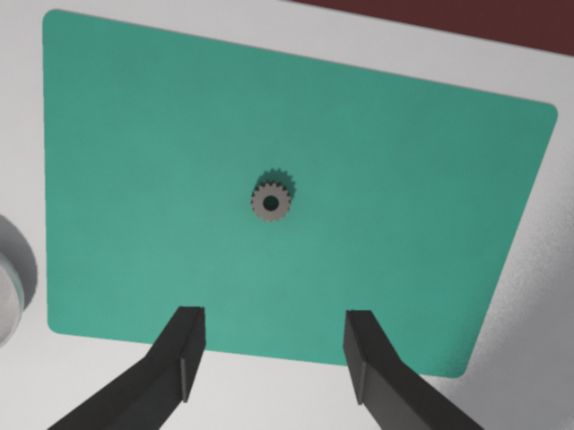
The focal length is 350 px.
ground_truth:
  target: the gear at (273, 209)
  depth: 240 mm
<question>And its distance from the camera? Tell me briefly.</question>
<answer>240 mm, as you mentioned.</answer>
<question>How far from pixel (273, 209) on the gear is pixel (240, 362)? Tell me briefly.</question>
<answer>I get 135 mm.</answer>
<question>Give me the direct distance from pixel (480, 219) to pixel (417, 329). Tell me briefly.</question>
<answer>I get 99 mm.</answer>
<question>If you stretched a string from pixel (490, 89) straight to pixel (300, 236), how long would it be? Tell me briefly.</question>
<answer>I get 162 mm.</answer>
